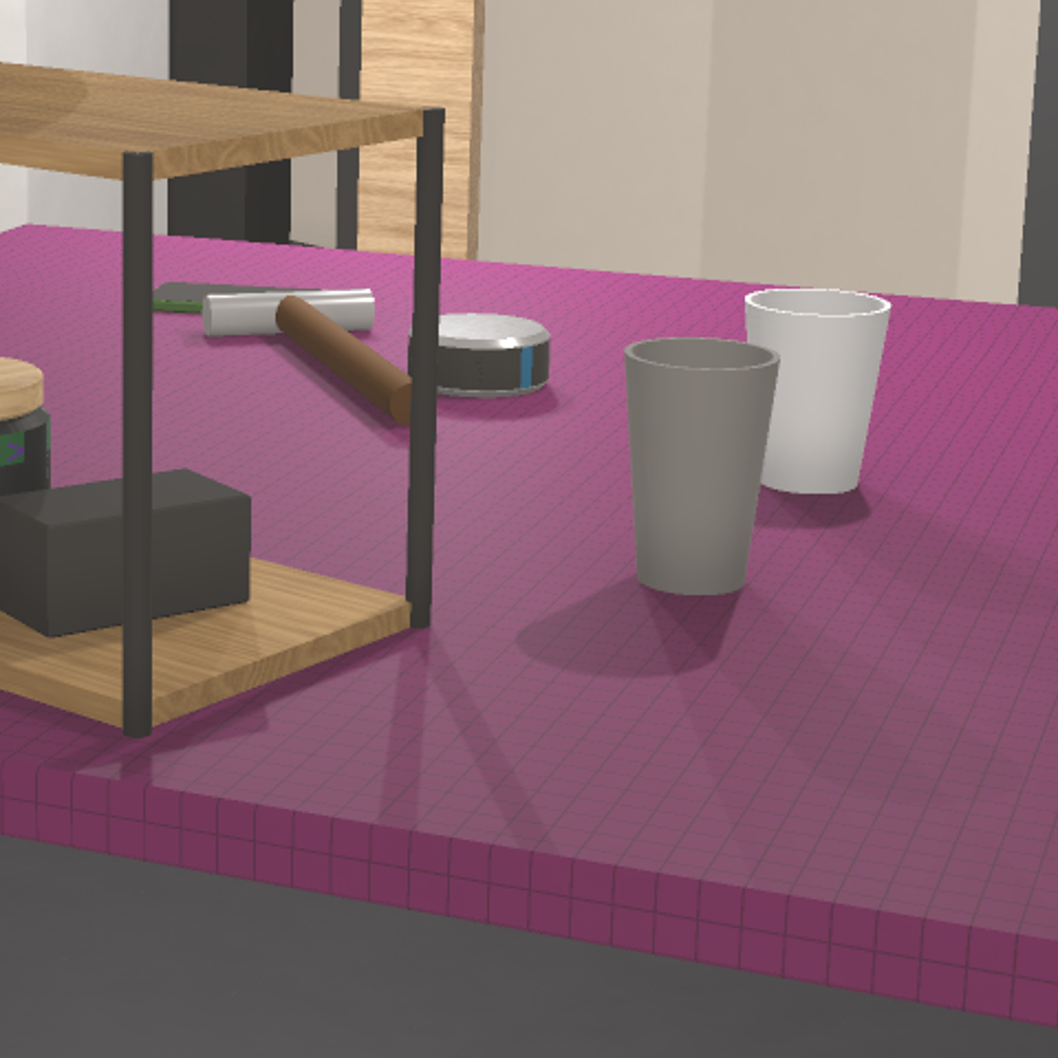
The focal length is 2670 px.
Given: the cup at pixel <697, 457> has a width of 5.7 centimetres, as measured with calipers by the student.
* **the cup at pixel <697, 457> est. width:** 5.7 centimetres.
